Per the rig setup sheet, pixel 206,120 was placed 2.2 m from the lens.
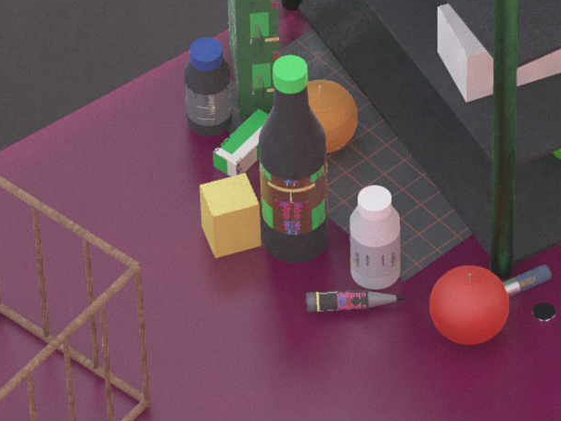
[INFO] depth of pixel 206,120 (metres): 2.2
